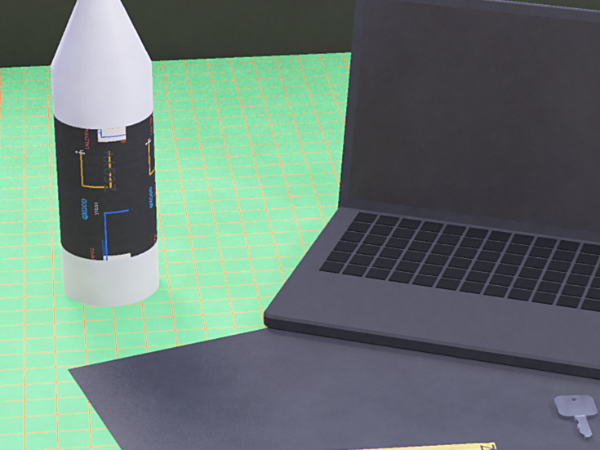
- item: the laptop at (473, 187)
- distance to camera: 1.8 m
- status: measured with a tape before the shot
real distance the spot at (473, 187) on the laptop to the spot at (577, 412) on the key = 0.3 m.
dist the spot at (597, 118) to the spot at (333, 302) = 0.3 m.
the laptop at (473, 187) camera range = 1.8 m.
